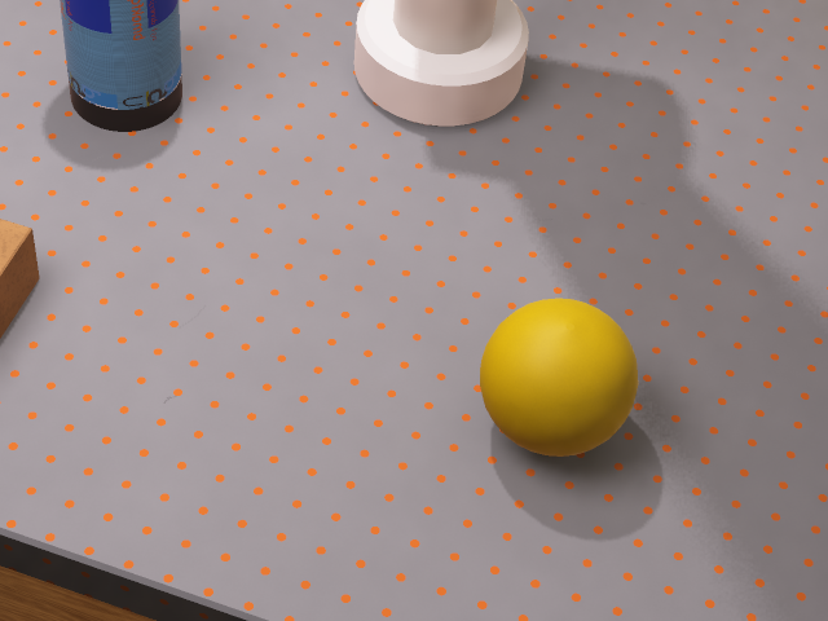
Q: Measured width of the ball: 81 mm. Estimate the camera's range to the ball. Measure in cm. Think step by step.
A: Real size = 8.1 cm (from the question)
Edge pixels: (480, 377), (637, 377)
Apparent size = 637 − 480 = 157 px
Focal length ≈ 1690 px
Distance from the camera = focal length × real size / apparent size = 1690 × 8.1 / 157 = 87.2 cm
